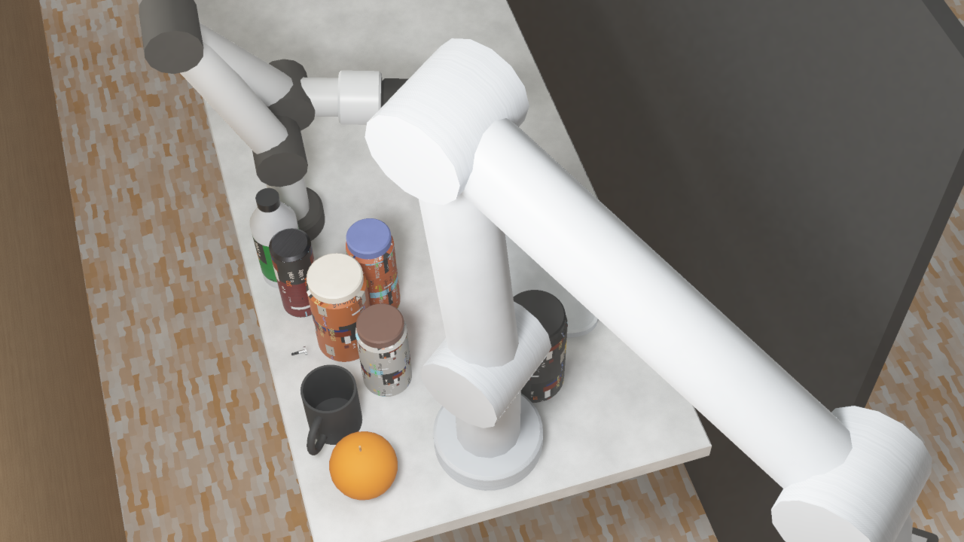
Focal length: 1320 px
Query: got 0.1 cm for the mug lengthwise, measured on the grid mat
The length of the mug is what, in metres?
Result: I think there's been a mix-up: it looks like 0.1 m, not 0.1 cm.
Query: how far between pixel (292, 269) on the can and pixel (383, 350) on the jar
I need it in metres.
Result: 0.17 m
